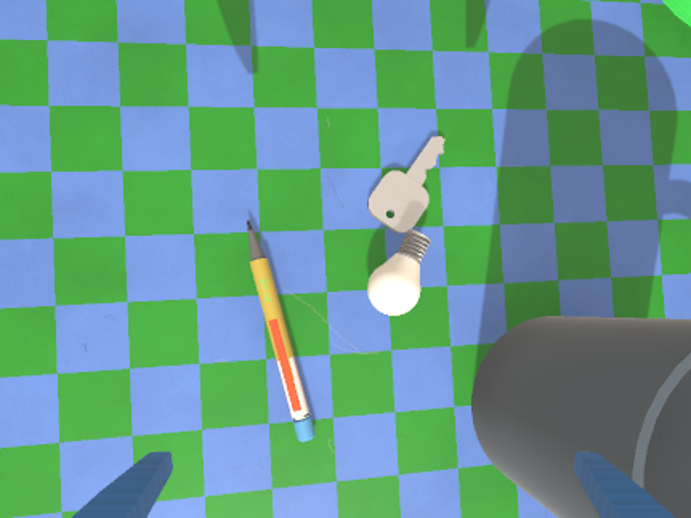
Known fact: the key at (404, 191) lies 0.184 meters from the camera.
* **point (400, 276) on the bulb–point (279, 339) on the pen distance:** 0.047 meters
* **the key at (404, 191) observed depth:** 0.184 meters
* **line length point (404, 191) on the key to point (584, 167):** 0.076 meters
